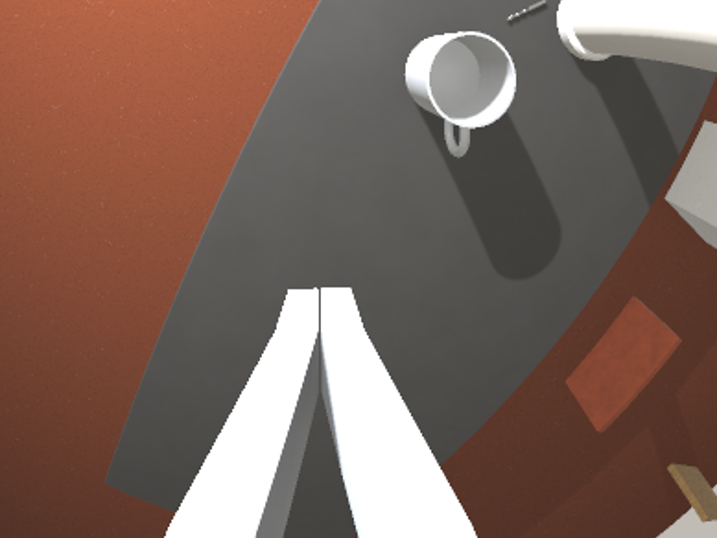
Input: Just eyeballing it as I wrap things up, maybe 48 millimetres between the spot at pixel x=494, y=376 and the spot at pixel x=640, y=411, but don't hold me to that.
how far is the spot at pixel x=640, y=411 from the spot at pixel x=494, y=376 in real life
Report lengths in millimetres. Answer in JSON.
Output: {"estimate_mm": 1907}
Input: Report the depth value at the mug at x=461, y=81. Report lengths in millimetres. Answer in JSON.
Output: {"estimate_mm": 440}
